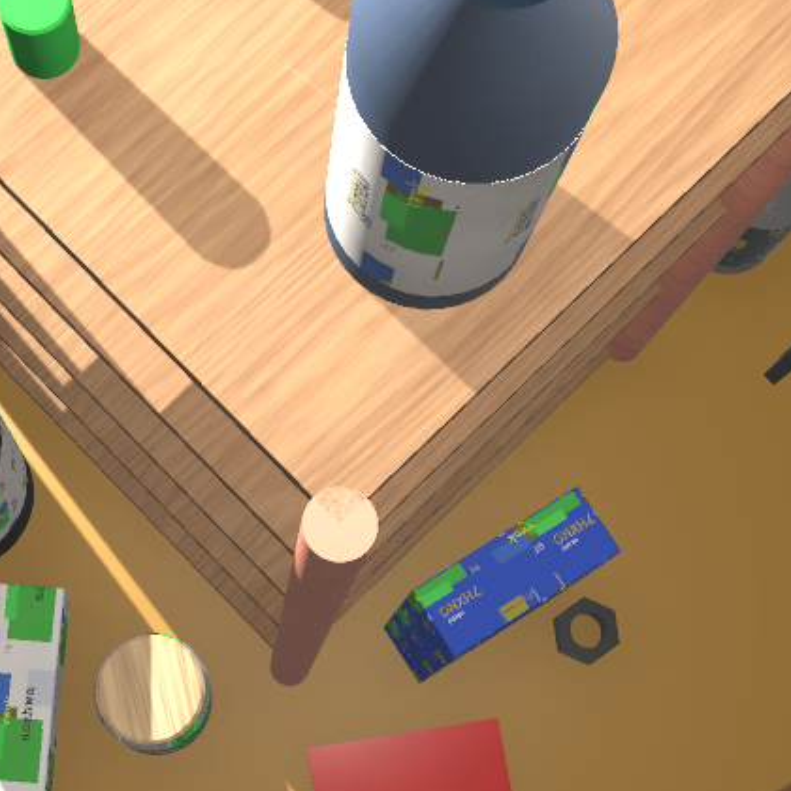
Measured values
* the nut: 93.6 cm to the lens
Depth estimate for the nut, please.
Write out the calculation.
Distance from the camera = 93.6 cm (given)
No estimate is needed, so the answer is 93.6 cm.
